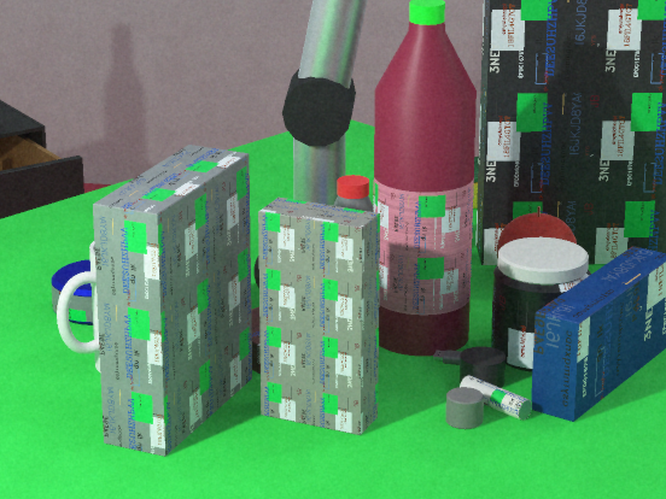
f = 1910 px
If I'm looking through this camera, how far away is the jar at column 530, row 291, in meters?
About 1.6 m.
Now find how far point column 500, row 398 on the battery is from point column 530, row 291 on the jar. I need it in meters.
About 0.1 m.
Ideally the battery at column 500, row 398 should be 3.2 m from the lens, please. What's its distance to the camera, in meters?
About 1.6 m.
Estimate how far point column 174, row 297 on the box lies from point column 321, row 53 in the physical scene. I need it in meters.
About 0.4 m.
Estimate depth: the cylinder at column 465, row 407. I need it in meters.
About 1.6 m.
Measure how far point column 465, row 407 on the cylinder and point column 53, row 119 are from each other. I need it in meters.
About 3.1 m.
